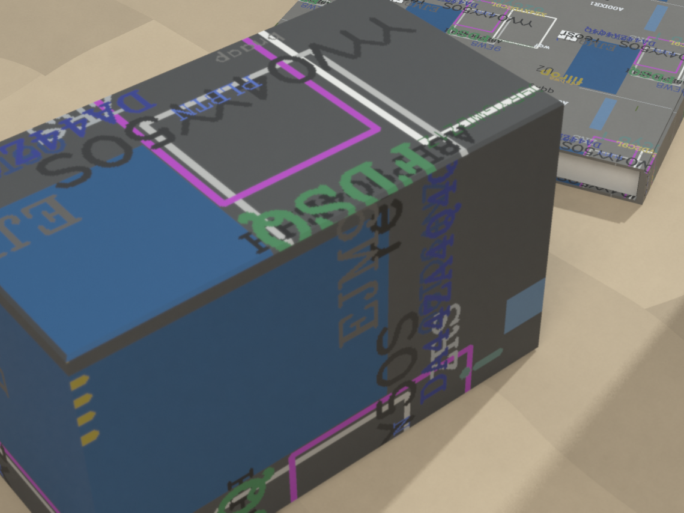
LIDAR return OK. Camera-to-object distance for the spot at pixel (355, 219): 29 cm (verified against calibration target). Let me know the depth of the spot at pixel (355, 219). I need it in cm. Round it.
29 cm
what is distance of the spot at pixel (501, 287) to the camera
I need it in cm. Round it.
34 cm
